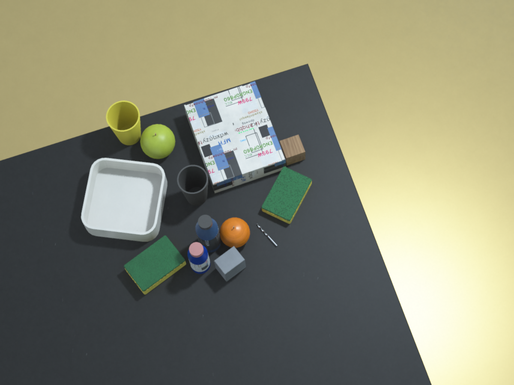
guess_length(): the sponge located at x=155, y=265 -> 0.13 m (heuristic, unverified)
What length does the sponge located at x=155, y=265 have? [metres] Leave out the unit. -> 0.11
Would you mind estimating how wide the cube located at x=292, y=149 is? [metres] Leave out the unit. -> 0.05
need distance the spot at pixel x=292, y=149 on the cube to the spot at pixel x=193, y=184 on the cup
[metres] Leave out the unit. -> 0.23
